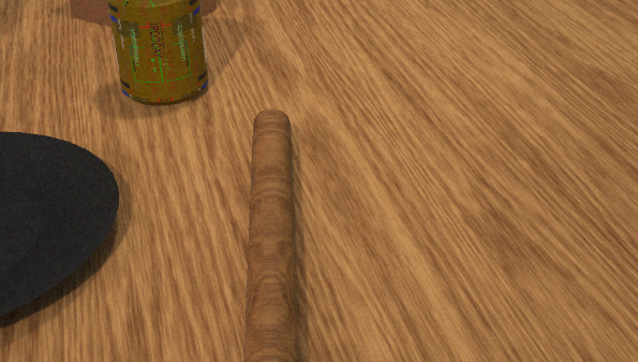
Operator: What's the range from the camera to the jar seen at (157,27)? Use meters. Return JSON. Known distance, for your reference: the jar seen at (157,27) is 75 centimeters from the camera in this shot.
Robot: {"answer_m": 0.75}
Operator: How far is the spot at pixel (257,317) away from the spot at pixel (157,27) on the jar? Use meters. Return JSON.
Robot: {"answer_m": 0.336}
